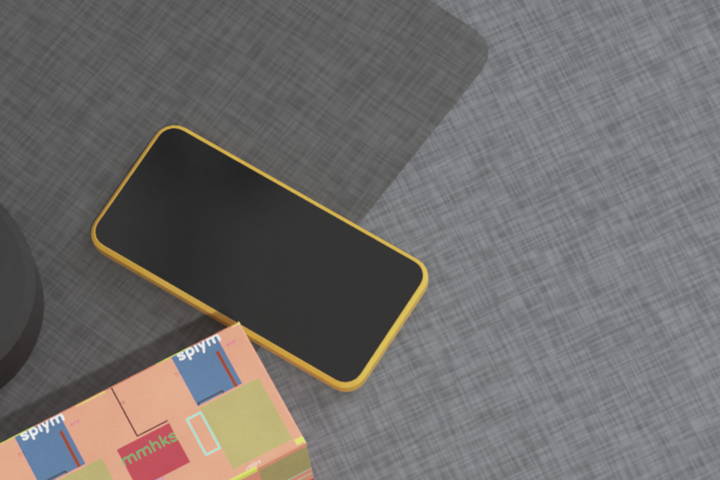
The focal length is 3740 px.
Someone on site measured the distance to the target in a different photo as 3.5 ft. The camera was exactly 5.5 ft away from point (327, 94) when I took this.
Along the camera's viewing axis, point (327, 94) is 5.5 ft out.
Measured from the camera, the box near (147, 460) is 5.1 ft away.
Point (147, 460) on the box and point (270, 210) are 0.5 ft apart.
